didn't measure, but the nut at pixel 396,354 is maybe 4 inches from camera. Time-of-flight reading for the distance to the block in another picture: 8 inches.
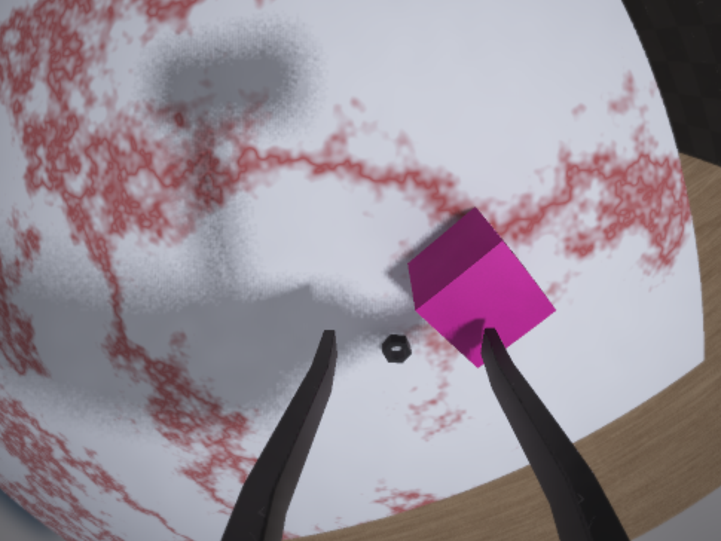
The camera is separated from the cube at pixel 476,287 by 6 inches.
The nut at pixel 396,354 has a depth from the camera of 9 inches.
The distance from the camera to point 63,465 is 14 inches.
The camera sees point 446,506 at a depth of 77 inches.
